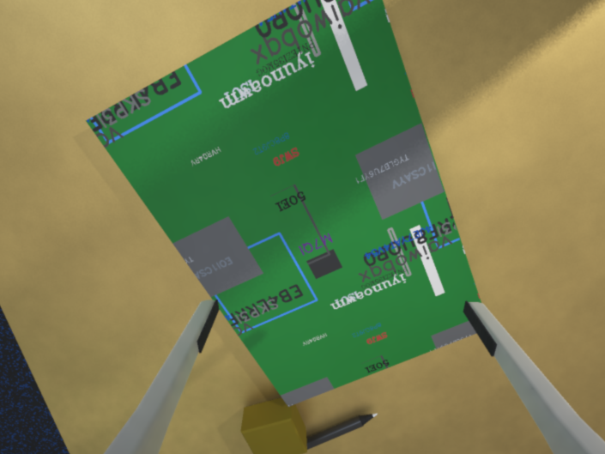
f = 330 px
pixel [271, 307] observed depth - 23.5 cm.
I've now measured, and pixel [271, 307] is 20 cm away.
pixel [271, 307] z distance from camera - 20 cm.
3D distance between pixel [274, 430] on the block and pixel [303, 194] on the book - 16.6 cm.
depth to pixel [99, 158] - 17.6 cm.
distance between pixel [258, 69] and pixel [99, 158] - 9.7 cm.
